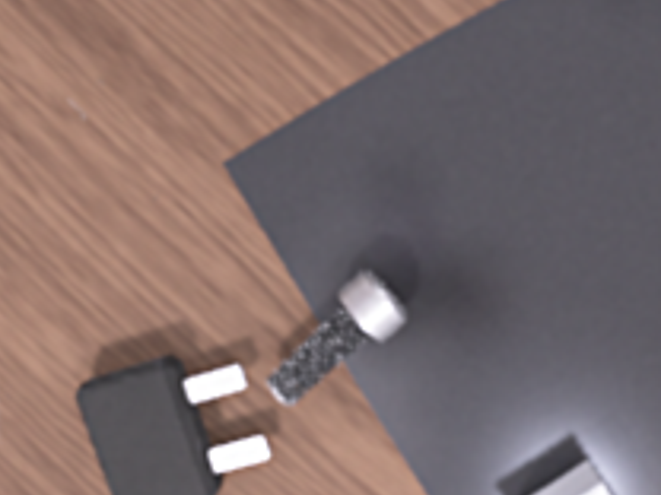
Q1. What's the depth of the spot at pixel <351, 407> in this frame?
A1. about 9.8 inches

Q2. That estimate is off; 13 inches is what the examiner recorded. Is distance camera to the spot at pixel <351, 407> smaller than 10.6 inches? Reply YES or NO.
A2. NO

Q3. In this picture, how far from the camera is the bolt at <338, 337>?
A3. about 12.2 inches

